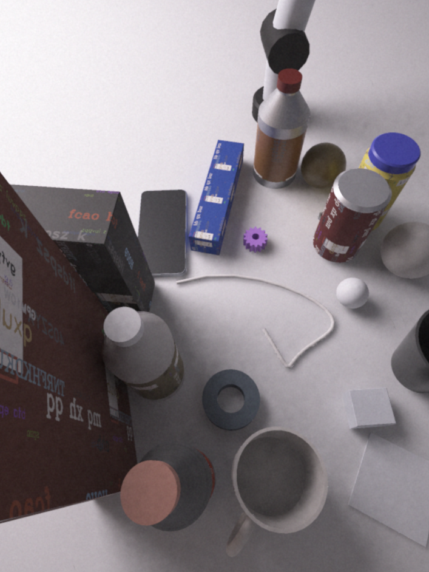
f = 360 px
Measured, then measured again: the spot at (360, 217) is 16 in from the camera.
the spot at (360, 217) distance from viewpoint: 16 in
